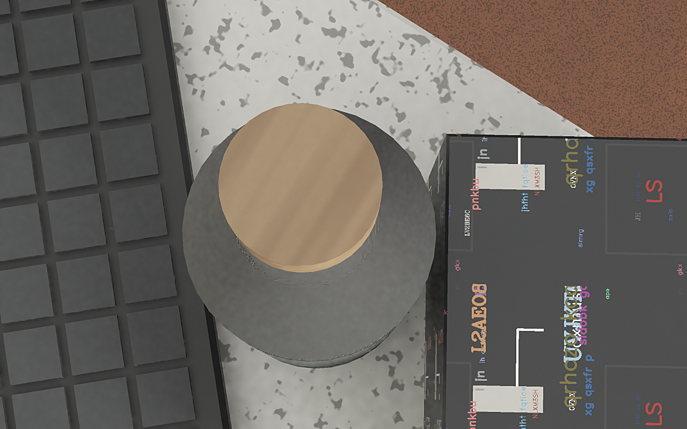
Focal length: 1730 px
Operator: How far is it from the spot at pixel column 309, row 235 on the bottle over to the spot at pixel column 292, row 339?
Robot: 3.3 in
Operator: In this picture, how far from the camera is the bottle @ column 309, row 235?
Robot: 12.4 in
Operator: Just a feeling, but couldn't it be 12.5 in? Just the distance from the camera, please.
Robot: 12.4 in
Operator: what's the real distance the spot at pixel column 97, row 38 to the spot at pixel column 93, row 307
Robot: 3.3 in
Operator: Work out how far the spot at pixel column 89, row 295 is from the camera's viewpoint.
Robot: 20.8 in
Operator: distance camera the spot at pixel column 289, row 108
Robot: 12.5 in
